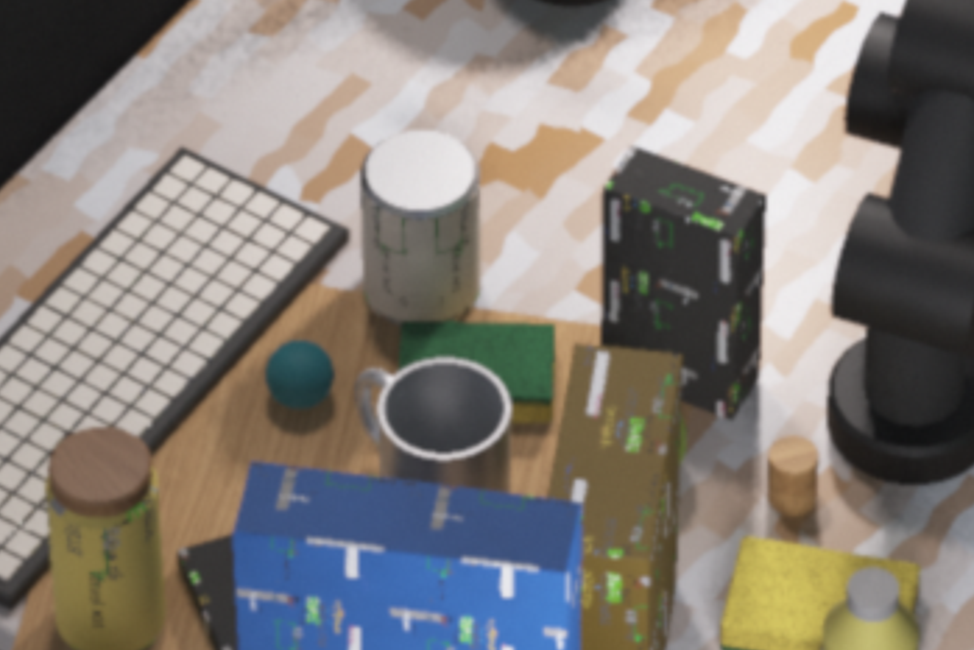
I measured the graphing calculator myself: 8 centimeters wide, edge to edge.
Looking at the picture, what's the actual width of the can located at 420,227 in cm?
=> about 7 centimeters
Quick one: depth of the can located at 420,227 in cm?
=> about 403 centimeters
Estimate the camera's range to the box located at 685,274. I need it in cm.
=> about 398 centimeters
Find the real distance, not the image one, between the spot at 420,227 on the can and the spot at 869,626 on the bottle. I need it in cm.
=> about 42 centimeters
